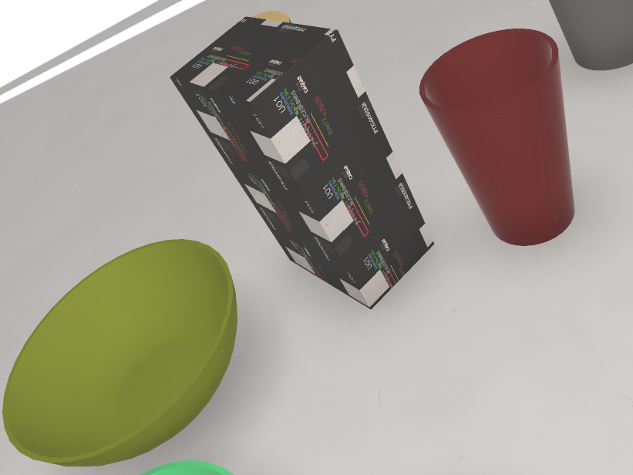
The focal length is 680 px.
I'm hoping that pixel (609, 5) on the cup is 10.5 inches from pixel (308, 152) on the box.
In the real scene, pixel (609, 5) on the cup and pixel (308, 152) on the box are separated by 9.6 inches, point to point.
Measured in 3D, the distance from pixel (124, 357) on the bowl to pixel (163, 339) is 1.2 inches.
